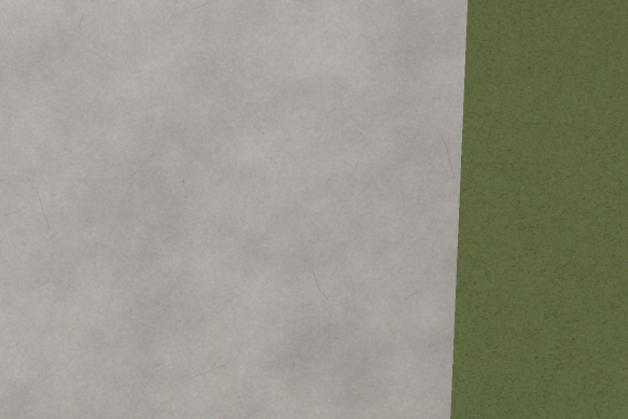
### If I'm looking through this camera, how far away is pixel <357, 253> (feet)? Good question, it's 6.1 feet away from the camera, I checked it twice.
Depth: 6.1 feet.

